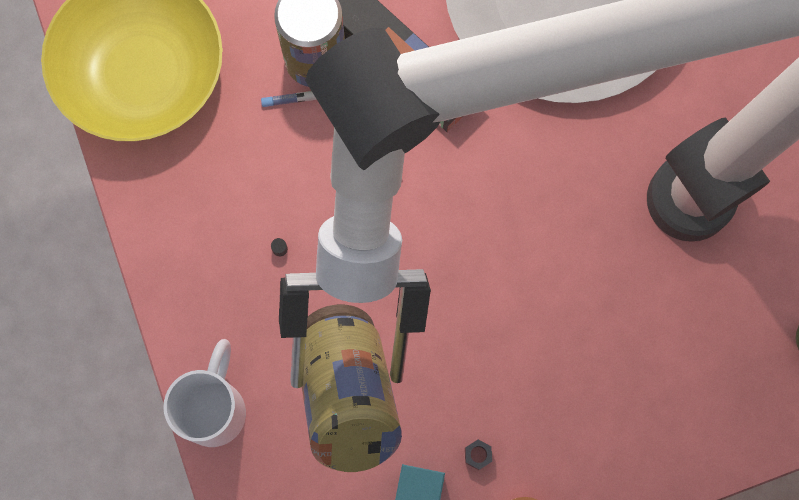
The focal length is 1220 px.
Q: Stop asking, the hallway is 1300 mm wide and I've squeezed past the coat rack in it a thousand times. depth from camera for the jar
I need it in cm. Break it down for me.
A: Physical size ≈ 14.7 cm
Edge pixels: (329, 305), (362, 471)
Apparent size = √((362 - 329)² + (471 - 305)²) = 169 px
Depth = focal length × physical size / apparent size = 1220 × 14.7 / 169 = 106.1 cm
